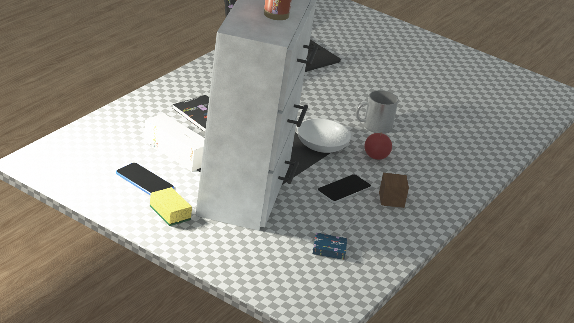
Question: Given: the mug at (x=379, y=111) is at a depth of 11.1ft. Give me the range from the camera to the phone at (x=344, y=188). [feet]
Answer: 10.3ft

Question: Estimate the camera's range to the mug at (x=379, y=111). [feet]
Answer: 11.1ft

